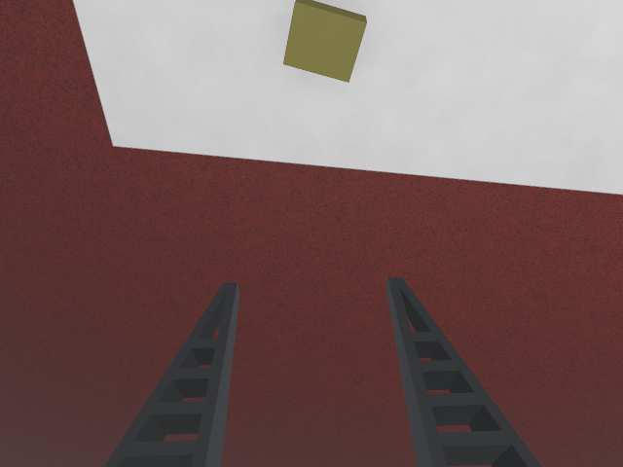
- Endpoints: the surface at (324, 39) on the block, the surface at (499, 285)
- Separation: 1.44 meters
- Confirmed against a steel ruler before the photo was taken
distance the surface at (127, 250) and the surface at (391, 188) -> Straight line: 1.07 meters.
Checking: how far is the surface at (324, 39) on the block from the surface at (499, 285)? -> No need to estimate: it's 1.44 meters.
